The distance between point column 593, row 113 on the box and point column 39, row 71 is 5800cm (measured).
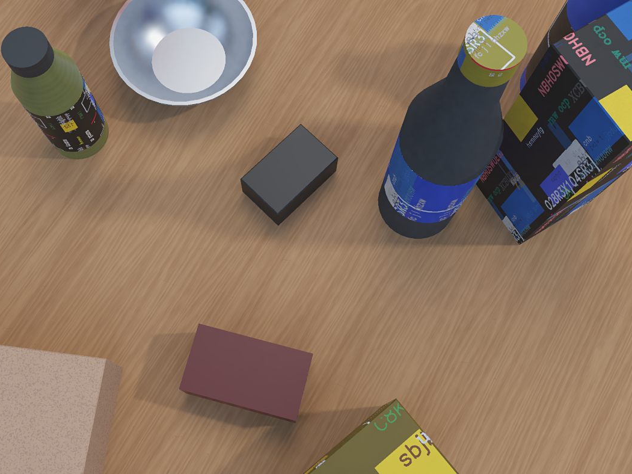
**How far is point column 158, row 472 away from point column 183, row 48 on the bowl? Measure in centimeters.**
I'd say 33.8cm.

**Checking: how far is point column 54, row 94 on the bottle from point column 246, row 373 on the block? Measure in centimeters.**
Approximately 23cm.

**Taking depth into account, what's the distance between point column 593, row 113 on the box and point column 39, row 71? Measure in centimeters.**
Roughly 33.8cm. The 5800cm figure must have the wrong number or unit.

